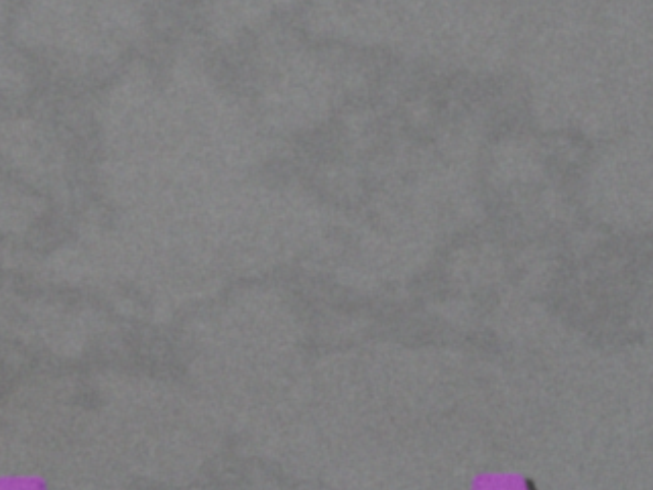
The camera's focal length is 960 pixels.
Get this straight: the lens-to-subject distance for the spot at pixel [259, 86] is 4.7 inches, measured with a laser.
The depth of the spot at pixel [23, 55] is 4.5 inches.
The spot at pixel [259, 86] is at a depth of 4.7 inches.
